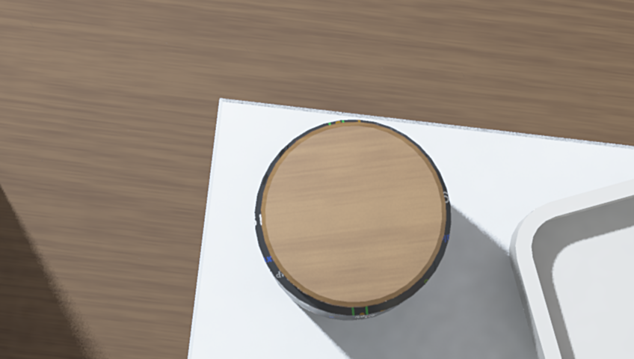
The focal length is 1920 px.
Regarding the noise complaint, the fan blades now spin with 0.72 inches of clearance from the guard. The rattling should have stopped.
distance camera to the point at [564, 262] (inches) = 38
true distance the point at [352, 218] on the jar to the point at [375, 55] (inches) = 37
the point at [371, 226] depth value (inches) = 33
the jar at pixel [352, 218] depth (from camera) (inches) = 33
